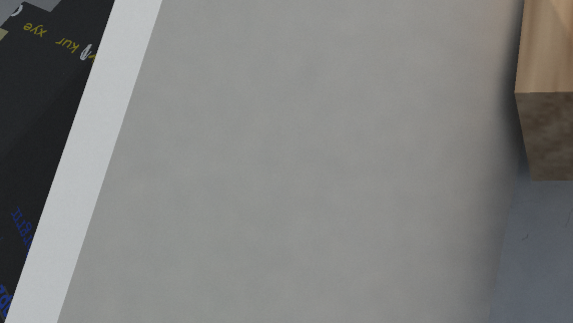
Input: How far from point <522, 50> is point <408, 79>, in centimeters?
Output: About 9.6cm apart.
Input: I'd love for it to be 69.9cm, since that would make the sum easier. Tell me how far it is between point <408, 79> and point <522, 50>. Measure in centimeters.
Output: Around 9.6cm.
